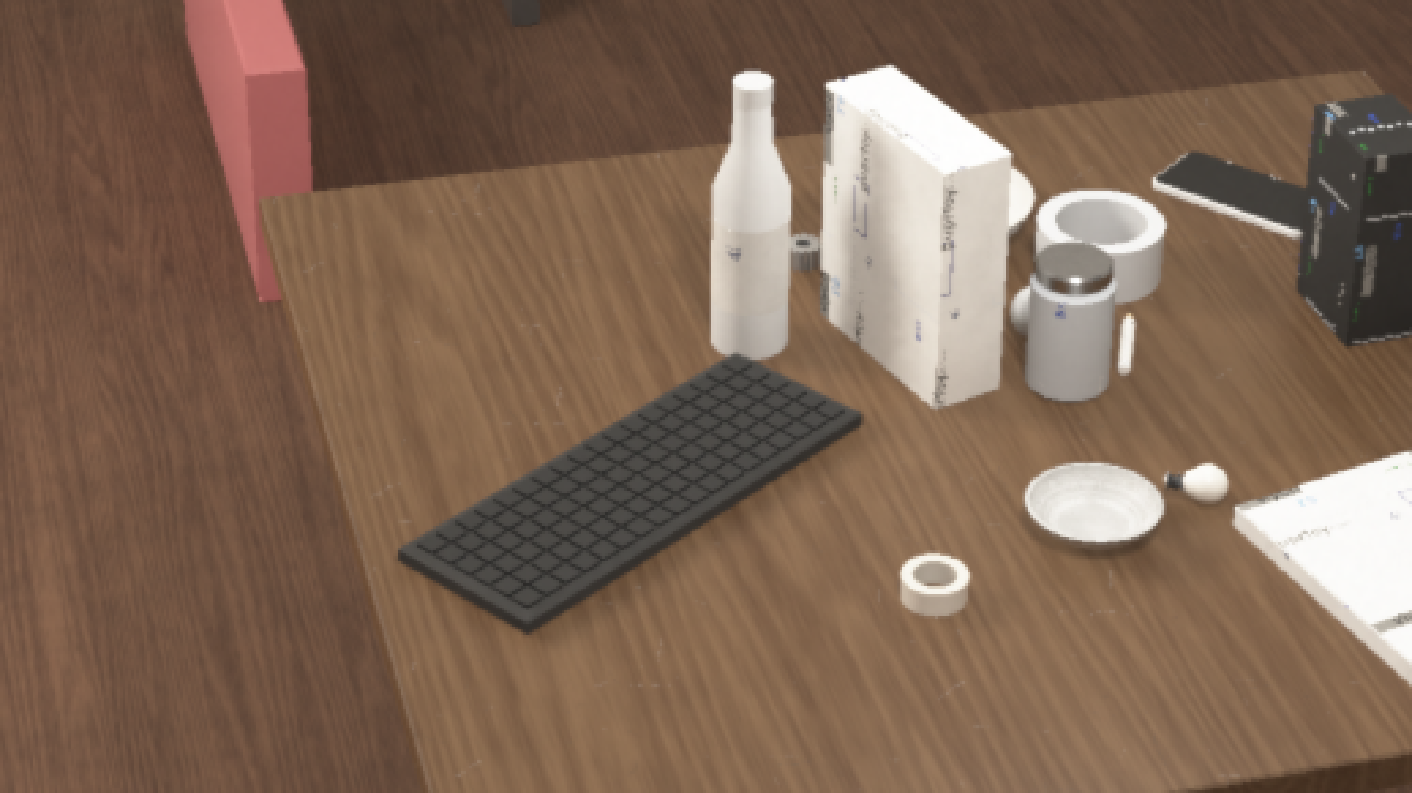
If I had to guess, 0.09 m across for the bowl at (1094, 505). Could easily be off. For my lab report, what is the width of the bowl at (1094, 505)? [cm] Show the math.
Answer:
Distance ≈ 255.3 cm
Endpoints: (1029, 506), (1162, 506)
Apparent size = 1162 - 1029 = 133 px
Focal length ≈ 3500 px
Actual size = distance · apparent size / focal length = 255.3 · 133 / 3500 = 9.7 cm
